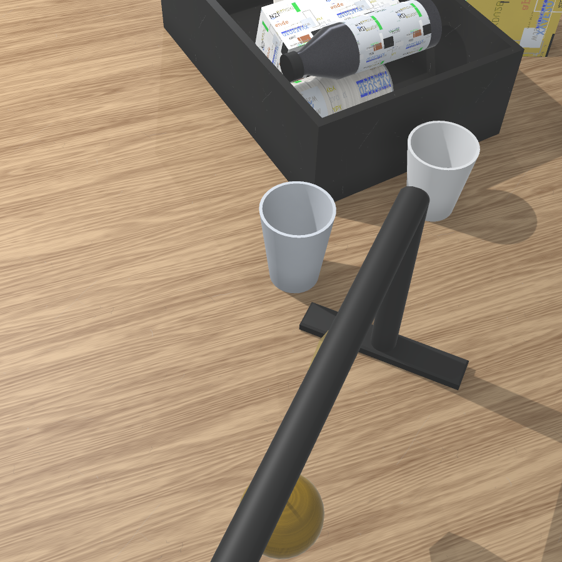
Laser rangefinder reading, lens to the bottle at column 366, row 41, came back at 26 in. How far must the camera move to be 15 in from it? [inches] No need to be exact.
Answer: That would be 11 in.
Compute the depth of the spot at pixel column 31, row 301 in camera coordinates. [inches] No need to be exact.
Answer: 24 in from the camera.
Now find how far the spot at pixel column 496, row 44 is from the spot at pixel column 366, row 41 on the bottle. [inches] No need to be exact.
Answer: 4 in
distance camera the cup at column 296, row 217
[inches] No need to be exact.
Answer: That's 24 in.
